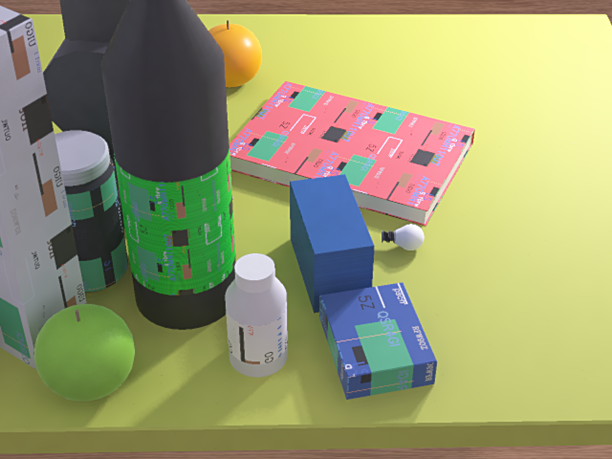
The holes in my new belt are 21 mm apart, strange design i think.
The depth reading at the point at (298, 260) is 916 mm.
